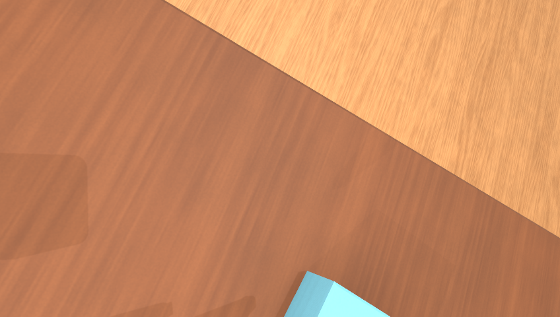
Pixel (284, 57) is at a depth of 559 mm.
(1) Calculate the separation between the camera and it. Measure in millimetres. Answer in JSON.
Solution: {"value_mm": 559}
